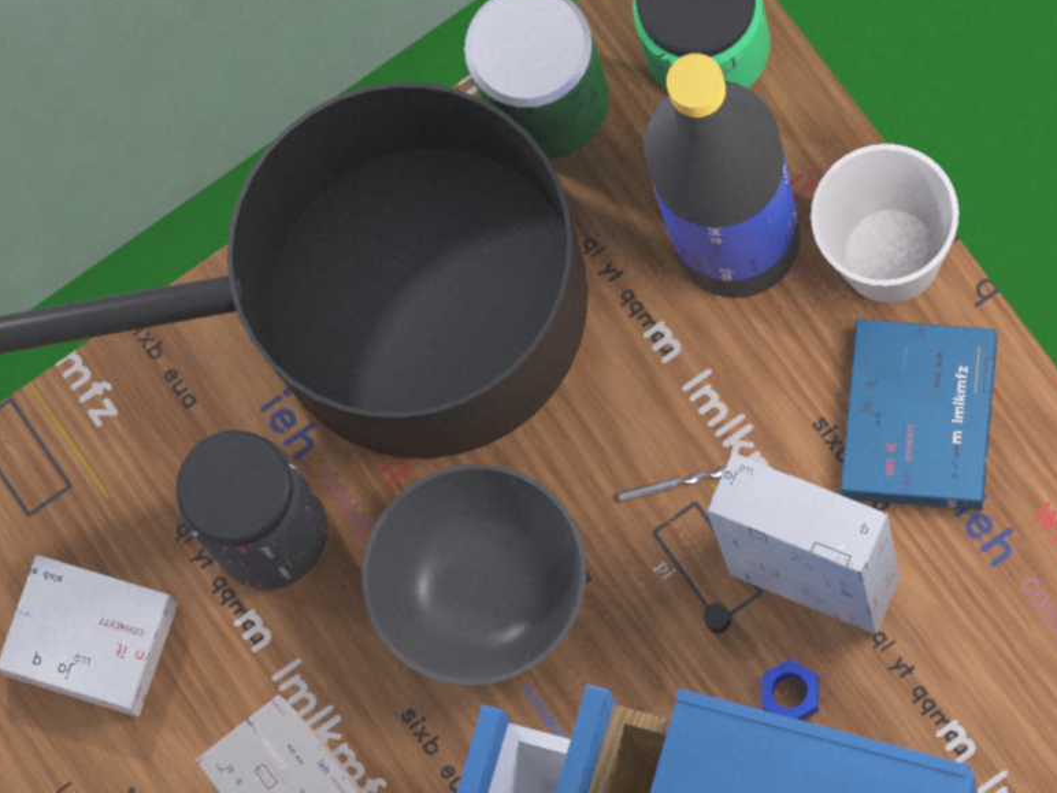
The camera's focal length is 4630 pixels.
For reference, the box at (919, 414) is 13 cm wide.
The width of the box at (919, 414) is 13 cm.
